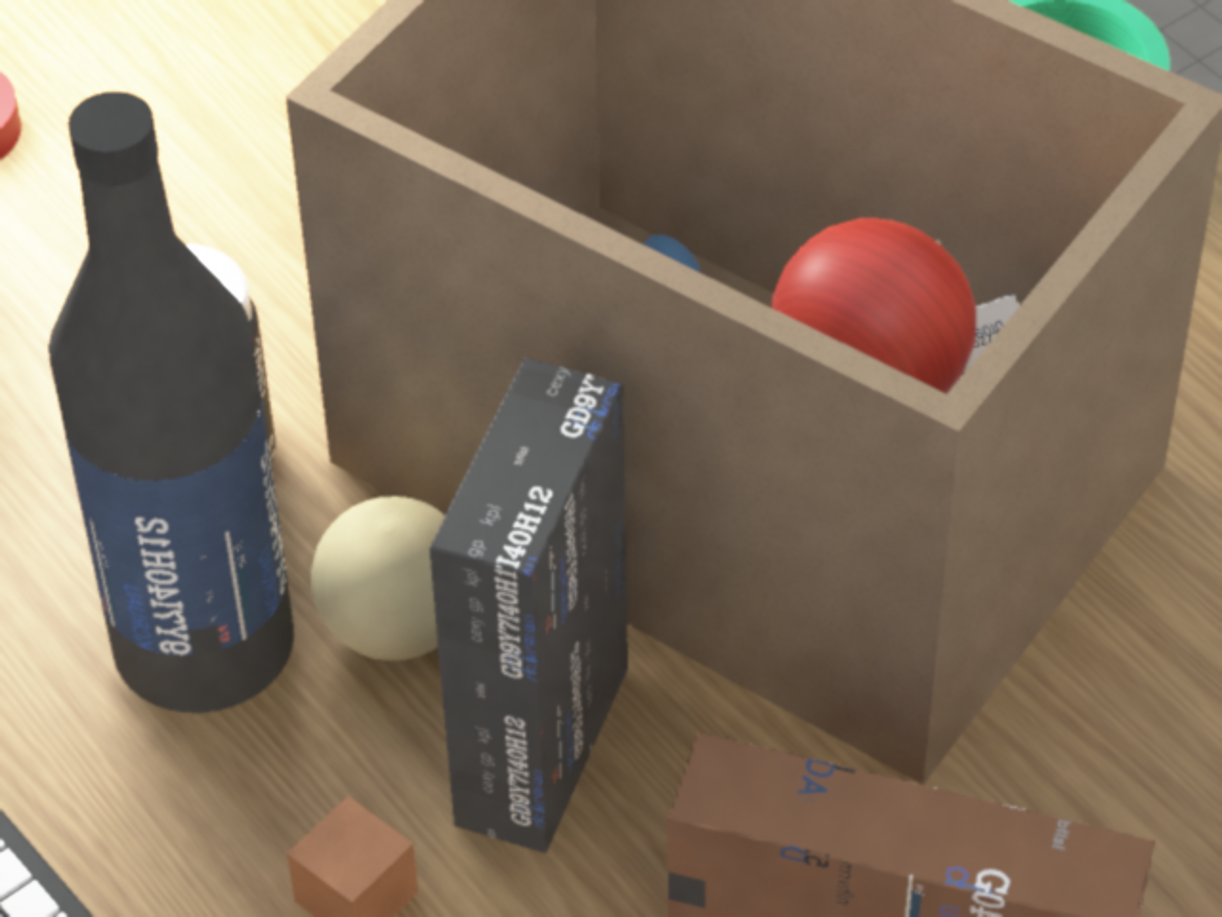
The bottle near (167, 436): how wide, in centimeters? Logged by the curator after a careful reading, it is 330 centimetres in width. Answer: 330 centimetres can't be right. It looks like about 7 centimetres.
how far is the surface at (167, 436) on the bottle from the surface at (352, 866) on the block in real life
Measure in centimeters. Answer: They're about 18 centimetres apart.
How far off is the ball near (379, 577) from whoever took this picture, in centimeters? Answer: Roughly 135 centimetres from the viewpoint.
